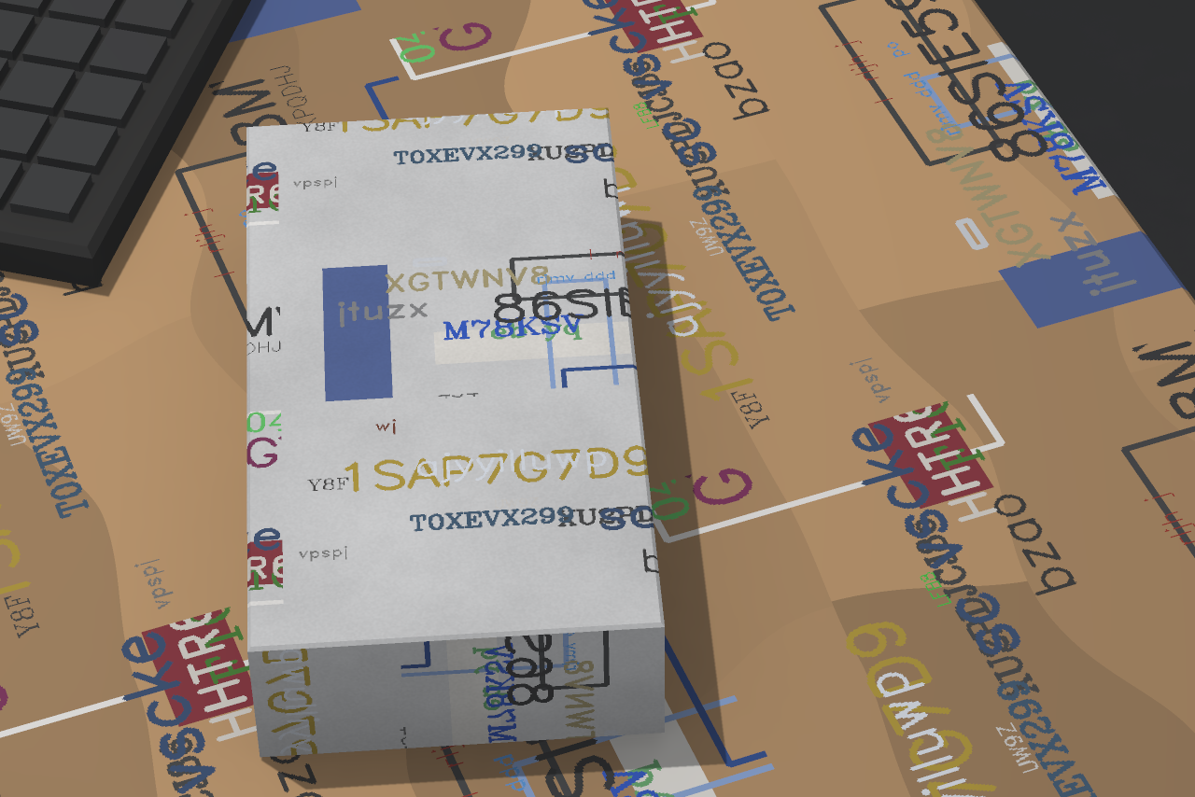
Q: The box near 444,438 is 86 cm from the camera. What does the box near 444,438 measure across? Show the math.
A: Distance = 86.0 cm (from the question)
Endpoints: (247, 442), (641, 419)
Span in pixels = sqrt((641 - 247)**2 + (442 - 419)**2) = 395 px
Focal length ~ 3730 px
Actual span = distance * span in pixels / focal length = 86.0 * 395 / 3730 = 9.1 cm
